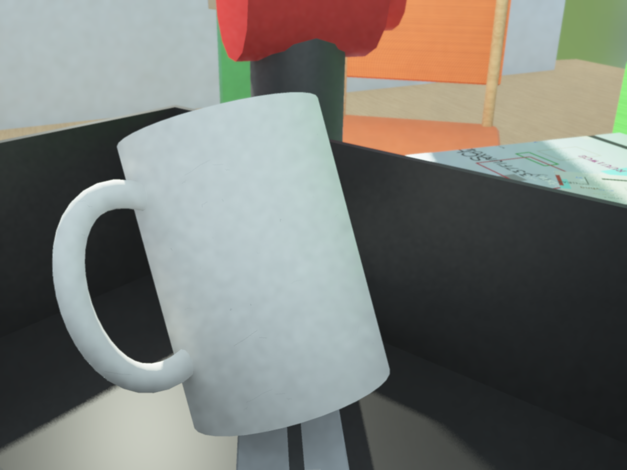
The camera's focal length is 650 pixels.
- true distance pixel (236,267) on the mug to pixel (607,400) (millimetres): 207
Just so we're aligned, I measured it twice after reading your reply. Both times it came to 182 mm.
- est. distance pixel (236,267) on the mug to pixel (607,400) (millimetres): 182
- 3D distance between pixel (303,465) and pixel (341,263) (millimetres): 70
